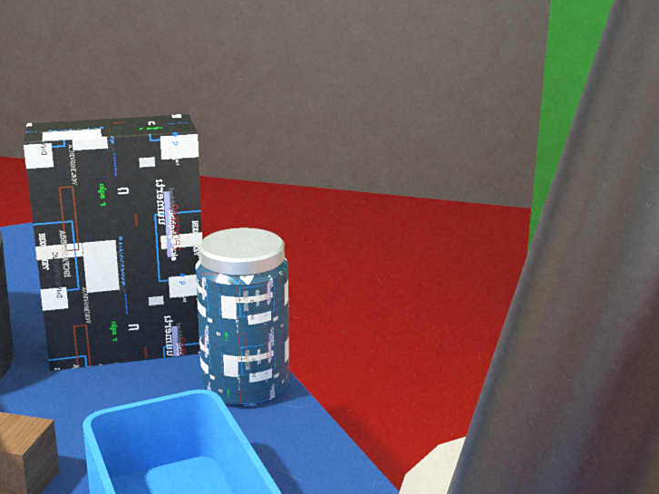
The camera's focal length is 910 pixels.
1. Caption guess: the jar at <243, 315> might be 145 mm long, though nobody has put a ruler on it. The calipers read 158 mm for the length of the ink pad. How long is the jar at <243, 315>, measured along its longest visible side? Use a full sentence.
The overall length of the jar at <243, 315> works out to 146 mm.
